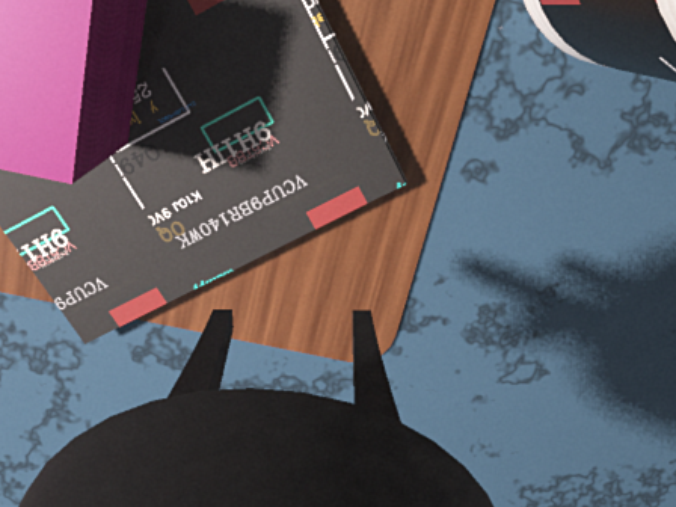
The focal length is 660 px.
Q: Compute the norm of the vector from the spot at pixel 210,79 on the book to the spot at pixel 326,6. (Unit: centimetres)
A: Approx. 4.2 centimeters
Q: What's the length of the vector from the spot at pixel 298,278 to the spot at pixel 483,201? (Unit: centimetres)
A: Approx. 6.8 centimeters
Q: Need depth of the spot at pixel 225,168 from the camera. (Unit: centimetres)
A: Approx. 20.4 centimeters
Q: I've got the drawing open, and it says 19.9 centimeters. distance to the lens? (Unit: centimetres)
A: 19.9 centimeters
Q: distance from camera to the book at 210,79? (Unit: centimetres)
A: Approx. 18.9 centimeters
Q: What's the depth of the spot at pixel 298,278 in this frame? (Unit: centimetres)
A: Approx. 22.2 centimeters
